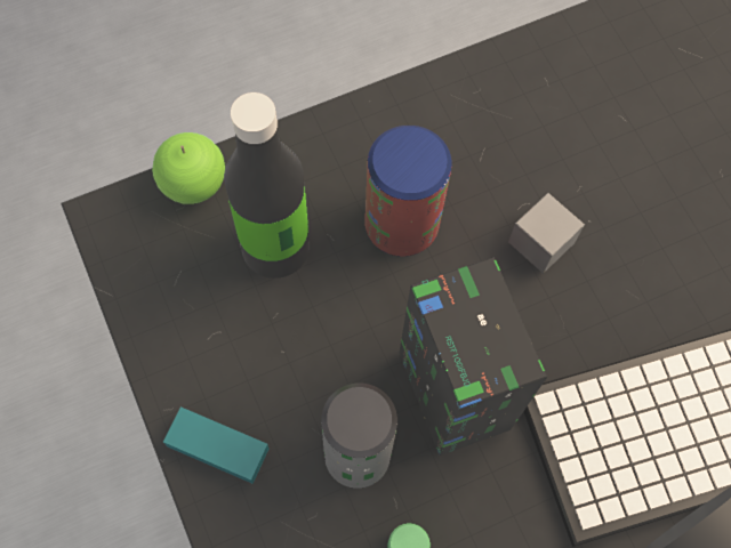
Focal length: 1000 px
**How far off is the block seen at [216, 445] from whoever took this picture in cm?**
roughly 79.9 centimeters

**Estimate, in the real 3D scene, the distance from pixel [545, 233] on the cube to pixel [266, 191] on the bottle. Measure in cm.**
roughly 25.5 centimeters

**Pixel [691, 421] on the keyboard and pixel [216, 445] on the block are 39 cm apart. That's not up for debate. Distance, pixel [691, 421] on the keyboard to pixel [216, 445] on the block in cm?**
39 centimeters

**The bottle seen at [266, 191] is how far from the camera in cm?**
roughly 73.6 centimeters

